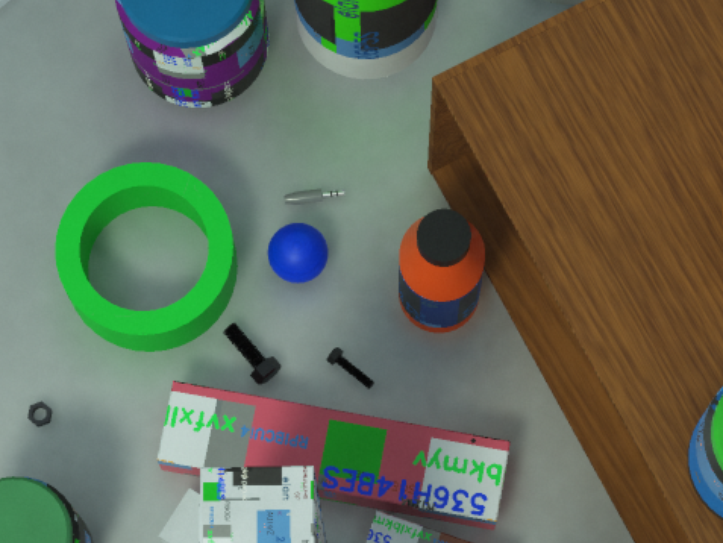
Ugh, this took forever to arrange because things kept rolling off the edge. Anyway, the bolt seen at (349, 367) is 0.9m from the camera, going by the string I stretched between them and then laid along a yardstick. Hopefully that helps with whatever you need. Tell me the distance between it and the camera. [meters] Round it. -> 0.9m.
